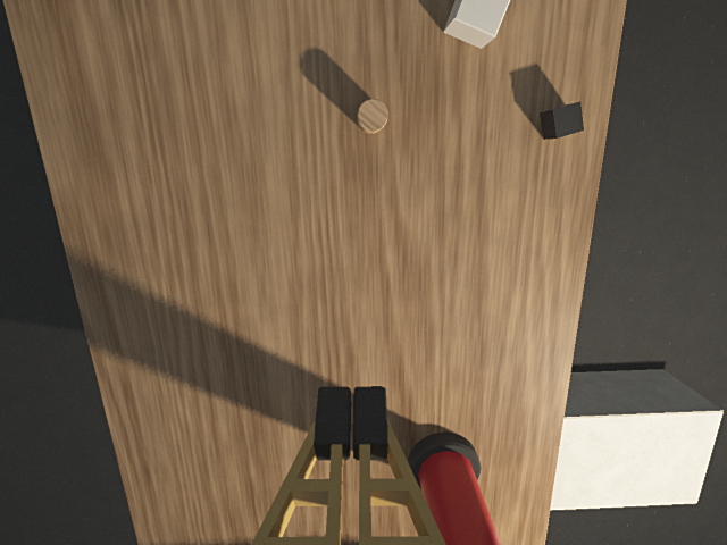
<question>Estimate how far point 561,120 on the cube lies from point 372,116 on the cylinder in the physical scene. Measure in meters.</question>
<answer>Approximately 0.178 meters.</answer>
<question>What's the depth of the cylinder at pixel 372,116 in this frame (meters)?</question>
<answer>Its depth is about 0.352 meters.</answer>
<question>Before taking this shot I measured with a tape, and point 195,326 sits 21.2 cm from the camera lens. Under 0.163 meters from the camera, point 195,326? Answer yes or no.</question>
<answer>No.</answer>
